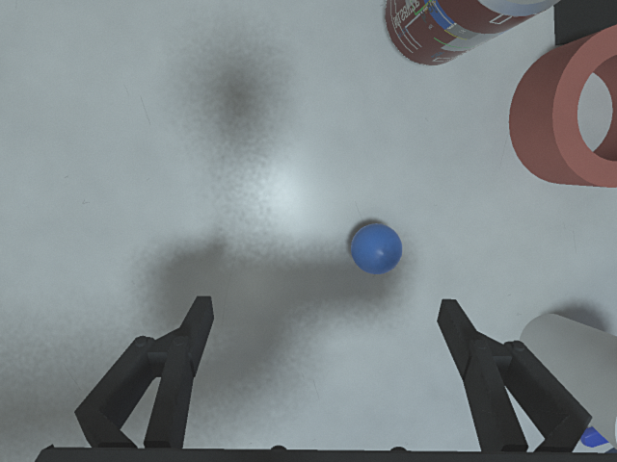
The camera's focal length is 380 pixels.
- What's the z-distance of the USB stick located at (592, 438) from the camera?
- 14.7 inches
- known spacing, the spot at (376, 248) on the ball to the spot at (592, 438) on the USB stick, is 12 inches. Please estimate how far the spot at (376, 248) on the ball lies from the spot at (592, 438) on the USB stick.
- 12 inches
